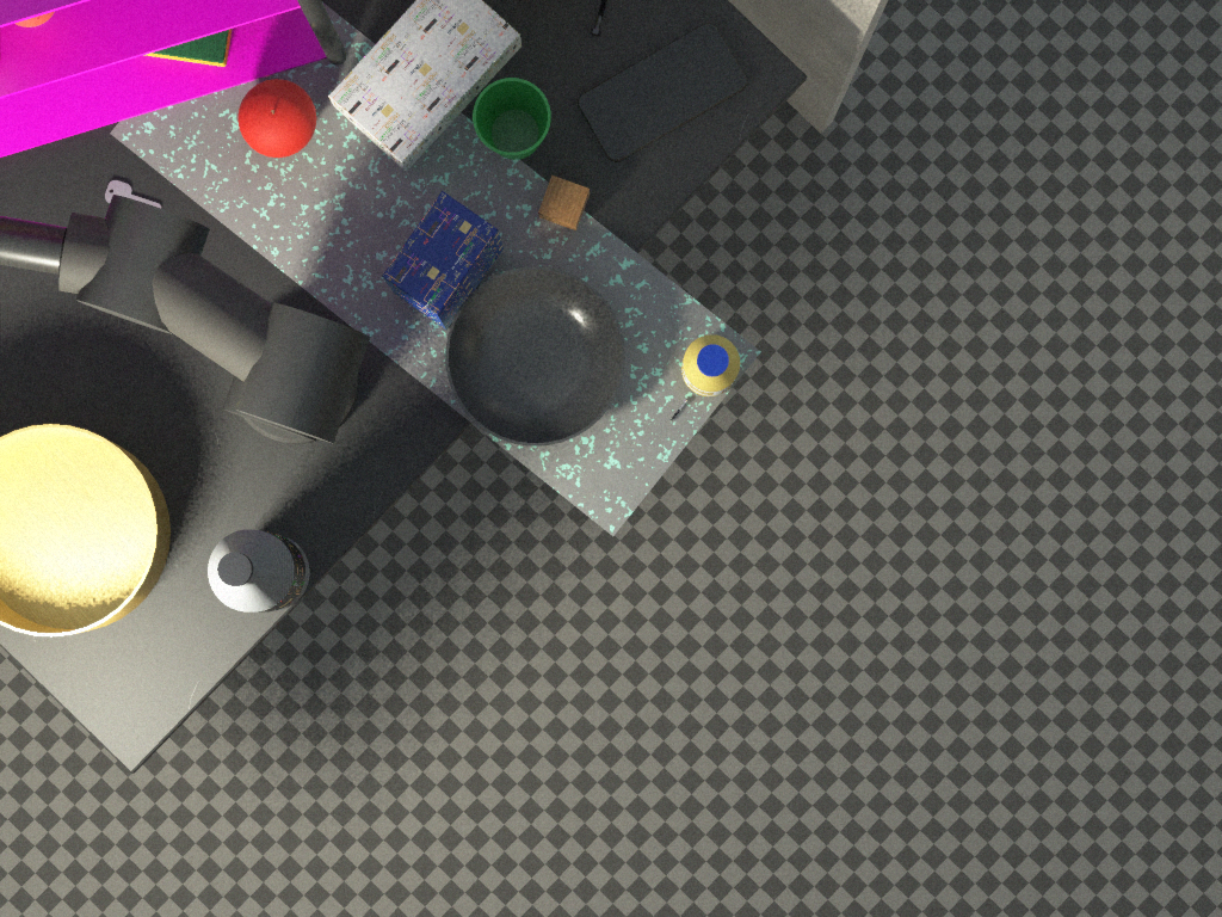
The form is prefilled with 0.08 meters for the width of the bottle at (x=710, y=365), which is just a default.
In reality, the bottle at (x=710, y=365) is 0.05 meters wide.
